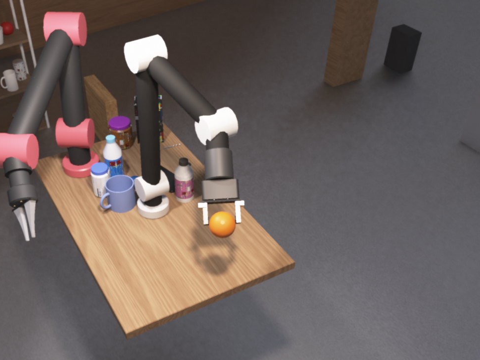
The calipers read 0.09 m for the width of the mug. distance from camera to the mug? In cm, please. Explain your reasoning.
Physical span ≈ 9.0 cm (given)
Edges: (105, 189), (135, 198)
Span in pixels = √((135 − 105)² + (198 − 189)²) = 31 px
Focal length ≈ 550 px
Distance = focal length × physical span ÷ span in pixels = 550 × 9.0 ÷ 31 = 159.7 cm
